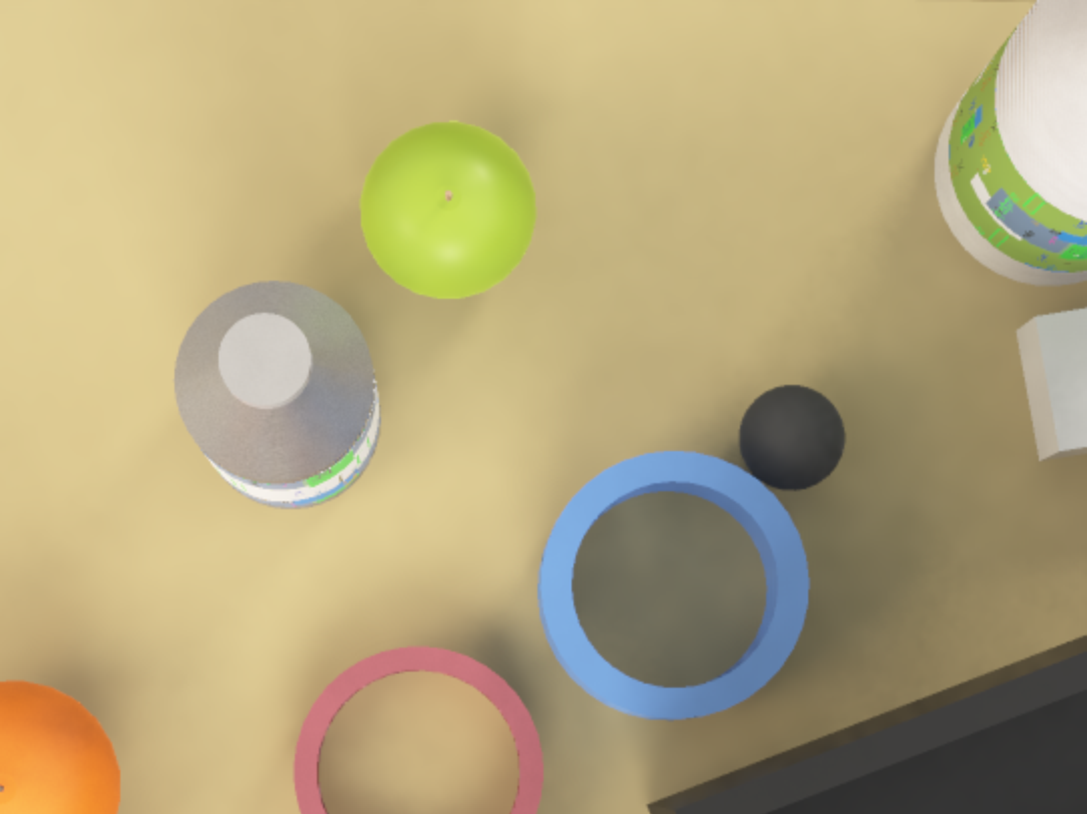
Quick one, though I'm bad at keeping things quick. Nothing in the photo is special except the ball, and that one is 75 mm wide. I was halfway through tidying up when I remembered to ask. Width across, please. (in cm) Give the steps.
Real span ~ 7.5 cm (your figure)
There's nothing to calculate: the width is 7.5 cm.
